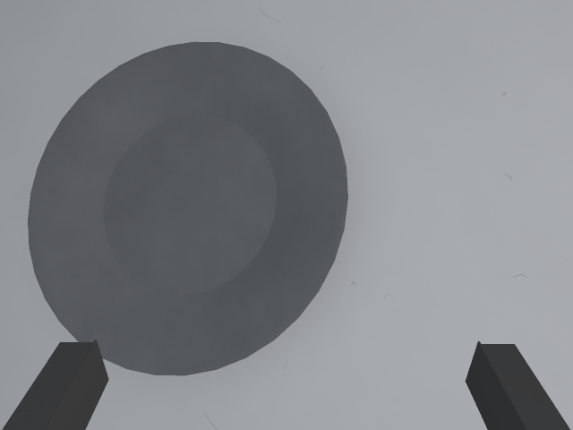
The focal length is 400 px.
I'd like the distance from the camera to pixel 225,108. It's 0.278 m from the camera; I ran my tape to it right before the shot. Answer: 0.278 m
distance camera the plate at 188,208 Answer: 0.271 m
